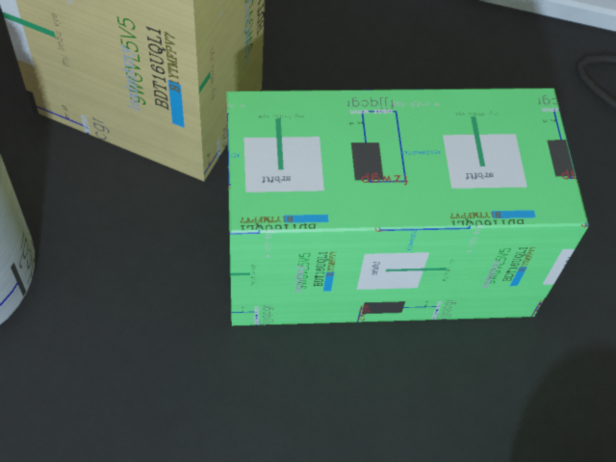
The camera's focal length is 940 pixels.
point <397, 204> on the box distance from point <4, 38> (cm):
24.3
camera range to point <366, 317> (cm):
40.1
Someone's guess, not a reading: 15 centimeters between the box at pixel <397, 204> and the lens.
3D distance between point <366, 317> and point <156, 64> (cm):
13.6
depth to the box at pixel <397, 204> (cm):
34.5
